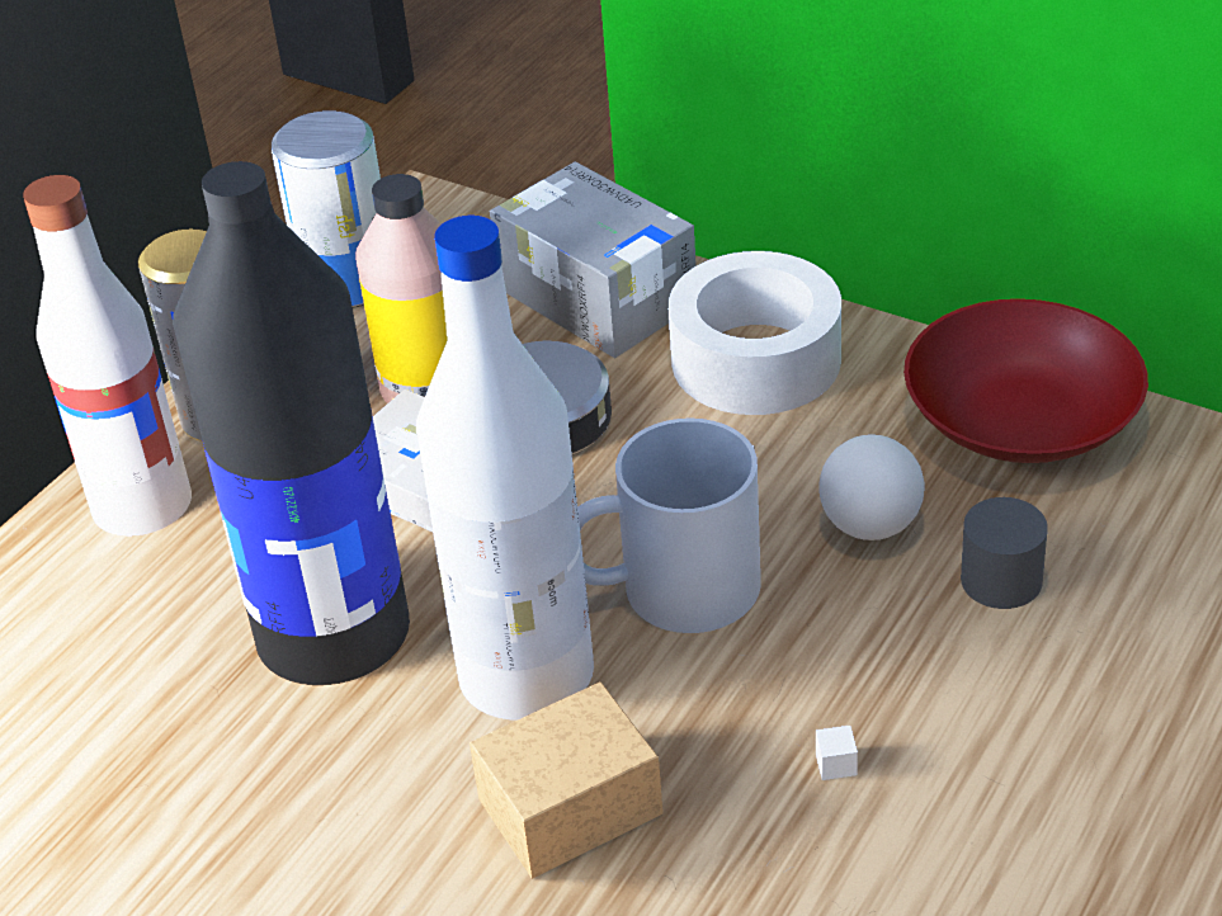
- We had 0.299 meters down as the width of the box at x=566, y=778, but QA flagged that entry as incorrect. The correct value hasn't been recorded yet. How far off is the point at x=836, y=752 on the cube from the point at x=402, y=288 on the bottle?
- Around 0.408 meters, point to point.
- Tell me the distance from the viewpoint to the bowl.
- I'd say 1.375 meters.
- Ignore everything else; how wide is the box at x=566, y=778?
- About 0.088 meters.
